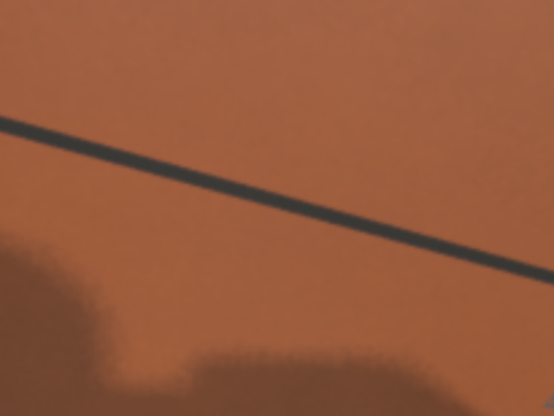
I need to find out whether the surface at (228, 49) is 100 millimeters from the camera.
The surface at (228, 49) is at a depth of 72 millimeters.
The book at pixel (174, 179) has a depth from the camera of 79 millimeters.
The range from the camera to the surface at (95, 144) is 76 millimeters.
